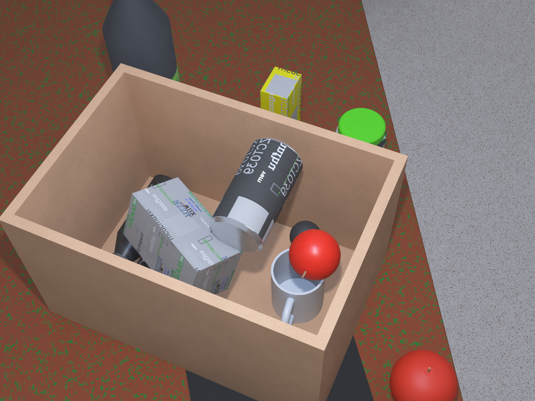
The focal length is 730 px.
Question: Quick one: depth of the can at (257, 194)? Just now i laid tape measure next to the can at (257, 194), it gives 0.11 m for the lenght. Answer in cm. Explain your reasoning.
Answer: True size ≈ 11.0 cm, as given
Opposite edges: (230, 246), (282, 141)
Apparent size = √((282 - 230)² + (246 - 141)²) = 117 px
Distance from the camera = focal length × true size / apparent size = 730 × 11.0 / 117 = 68.6 cm
